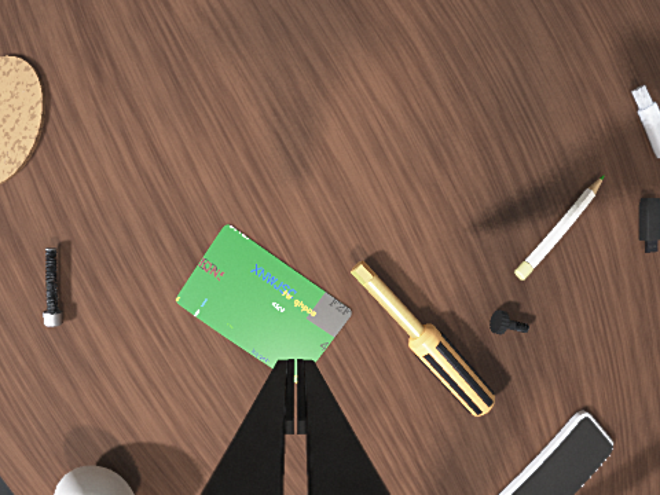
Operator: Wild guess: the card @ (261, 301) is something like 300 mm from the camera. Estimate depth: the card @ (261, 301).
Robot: 220 mm.
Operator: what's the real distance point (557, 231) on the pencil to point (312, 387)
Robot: 198 mm.
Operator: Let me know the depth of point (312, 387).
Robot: 103 mm.
